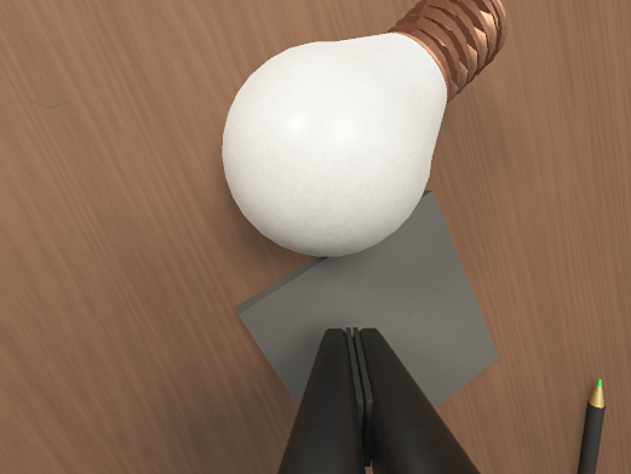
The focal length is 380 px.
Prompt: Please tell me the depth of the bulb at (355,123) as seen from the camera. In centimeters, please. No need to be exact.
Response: Approx. 7cm

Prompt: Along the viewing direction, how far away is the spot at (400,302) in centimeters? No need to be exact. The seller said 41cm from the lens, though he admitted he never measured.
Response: Approx. 14cm

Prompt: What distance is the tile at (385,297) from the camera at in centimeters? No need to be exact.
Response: Approx. 13cm

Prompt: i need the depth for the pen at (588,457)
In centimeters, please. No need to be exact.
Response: Approx. 19cm

